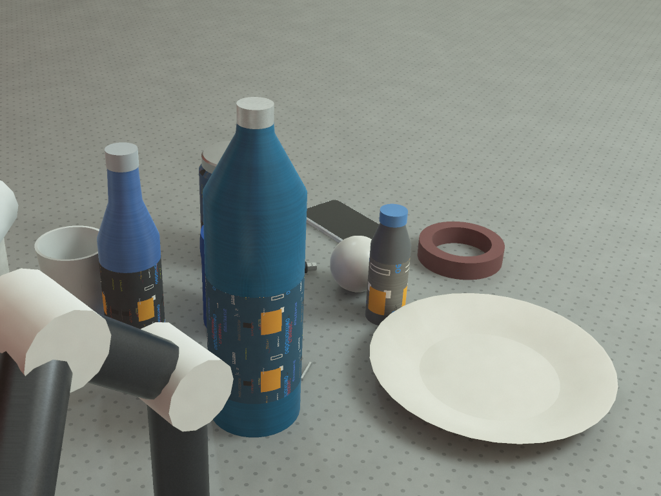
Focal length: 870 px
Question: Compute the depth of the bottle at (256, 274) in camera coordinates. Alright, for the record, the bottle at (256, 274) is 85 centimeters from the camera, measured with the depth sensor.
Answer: 85 centimeters.

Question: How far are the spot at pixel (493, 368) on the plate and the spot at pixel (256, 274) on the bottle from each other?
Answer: Around 37.3 centimeters.

